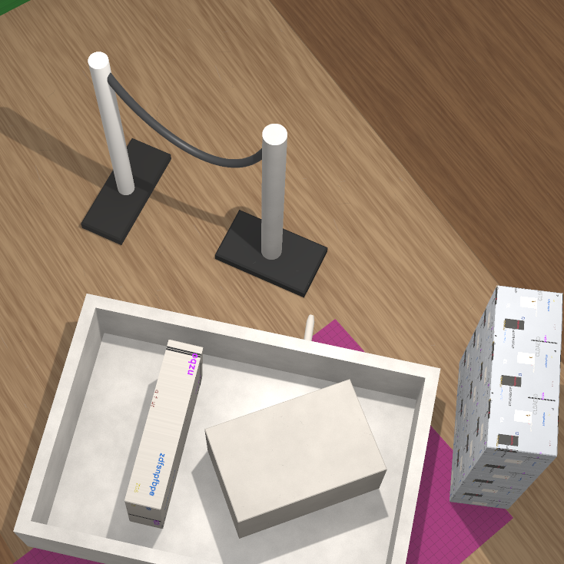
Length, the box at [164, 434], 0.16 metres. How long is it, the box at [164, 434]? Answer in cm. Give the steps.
Actual span ≈ 16.0 cm (as stated)
Answer: 16.0 cm
